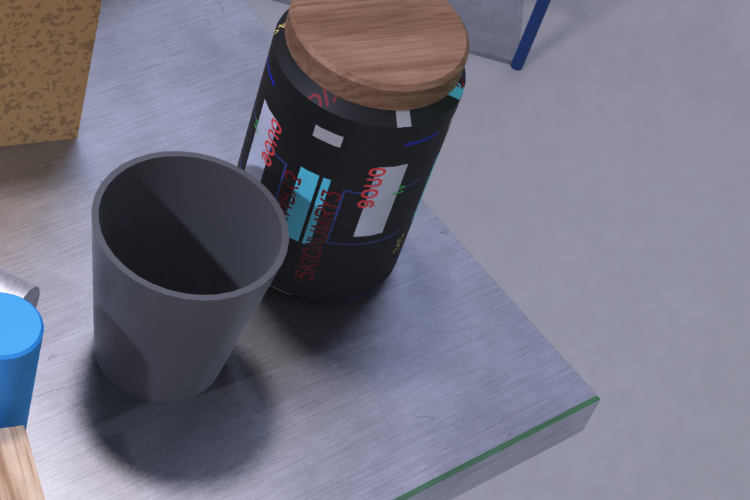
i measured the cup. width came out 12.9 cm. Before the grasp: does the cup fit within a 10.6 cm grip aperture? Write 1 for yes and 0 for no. 0
